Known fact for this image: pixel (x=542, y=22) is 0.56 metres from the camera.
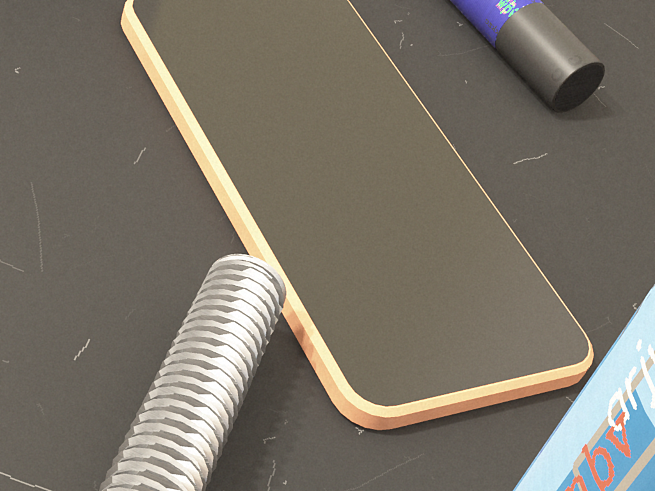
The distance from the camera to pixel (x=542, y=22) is 0.56 metres.
